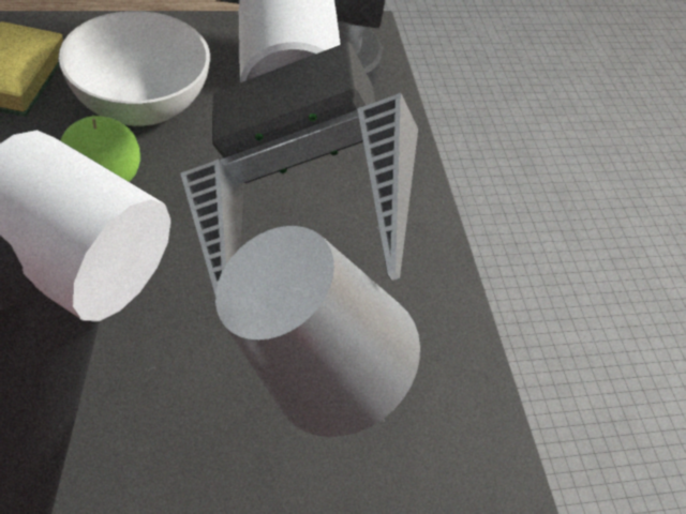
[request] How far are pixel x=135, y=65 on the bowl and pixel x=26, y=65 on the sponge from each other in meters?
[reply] About 0.103 metres.
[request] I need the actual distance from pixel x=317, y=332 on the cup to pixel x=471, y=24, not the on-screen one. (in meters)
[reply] I get 2.172 metres.
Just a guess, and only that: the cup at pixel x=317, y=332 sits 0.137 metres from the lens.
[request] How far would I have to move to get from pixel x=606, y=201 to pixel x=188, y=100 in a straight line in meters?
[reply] That's roughly 1.456 metres.
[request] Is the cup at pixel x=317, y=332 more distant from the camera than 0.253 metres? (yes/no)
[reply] Yes
